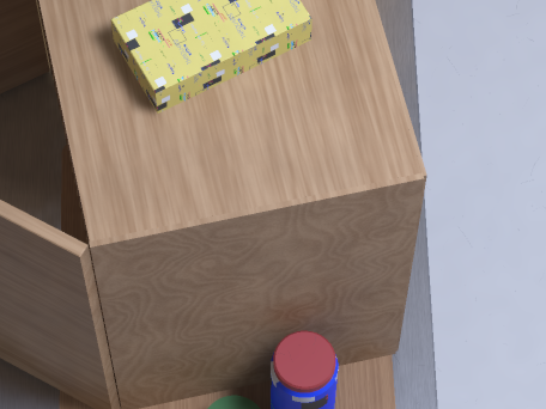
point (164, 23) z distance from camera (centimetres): 180
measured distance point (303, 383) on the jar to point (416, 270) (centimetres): 27
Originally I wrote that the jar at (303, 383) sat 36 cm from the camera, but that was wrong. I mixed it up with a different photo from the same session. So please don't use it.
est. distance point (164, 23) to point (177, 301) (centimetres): 28
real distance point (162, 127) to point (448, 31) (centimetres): 166
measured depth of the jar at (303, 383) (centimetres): 200
